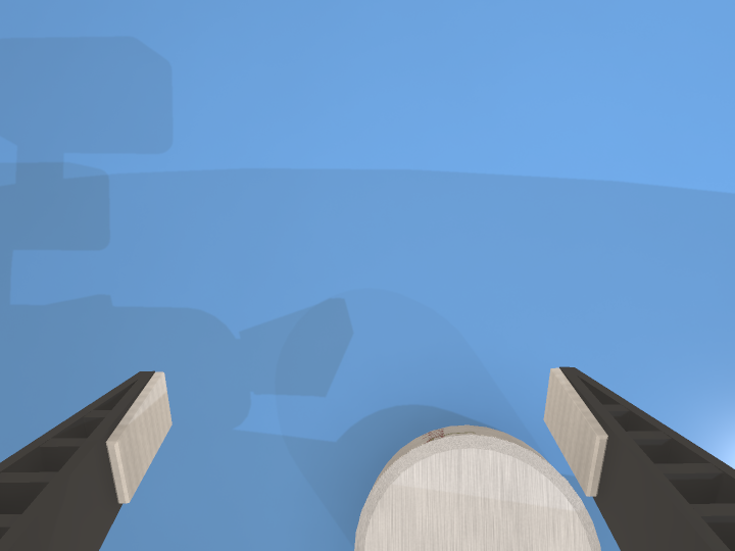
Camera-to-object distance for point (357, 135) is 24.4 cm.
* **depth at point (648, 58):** 23.1 cm.
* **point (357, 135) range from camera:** 24.4 cm.
